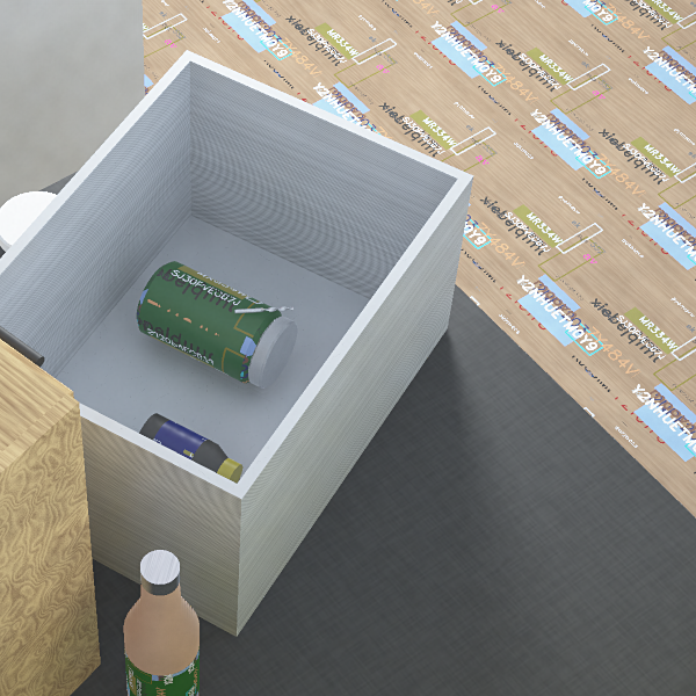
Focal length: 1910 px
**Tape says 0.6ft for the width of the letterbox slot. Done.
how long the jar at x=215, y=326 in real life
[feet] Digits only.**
0.5

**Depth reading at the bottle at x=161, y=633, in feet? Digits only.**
4.8

